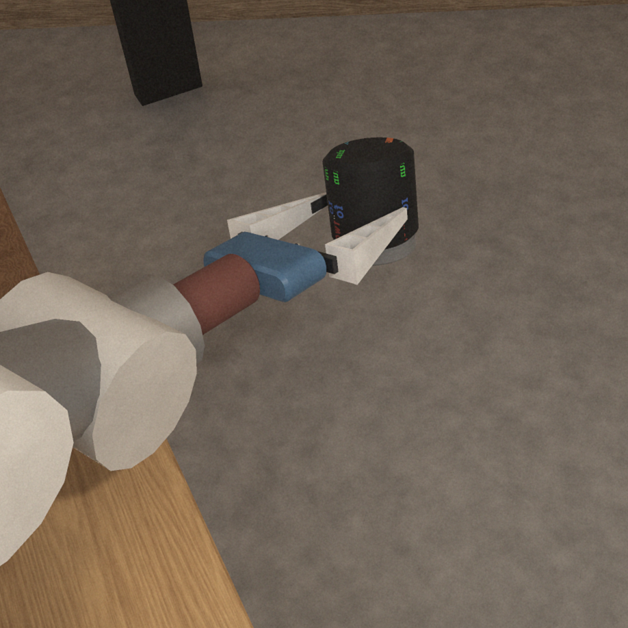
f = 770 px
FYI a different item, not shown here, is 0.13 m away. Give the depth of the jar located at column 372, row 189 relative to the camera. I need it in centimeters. The jar located at column 372, row 189 sits about 65.7 cm away.
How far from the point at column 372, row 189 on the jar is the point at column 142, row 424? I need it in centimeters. 28.7 cm
